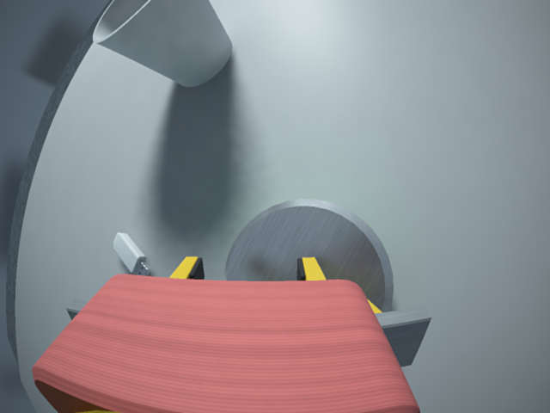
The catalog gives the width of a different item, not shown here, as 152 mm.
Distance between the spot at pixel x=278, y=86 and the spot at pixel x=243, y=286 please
about 164 mm

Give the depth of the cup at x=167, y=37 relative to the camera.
about 139 mm

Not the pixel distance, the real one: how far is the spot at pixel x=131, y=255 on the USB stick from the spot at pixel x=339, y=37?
about 239 mm

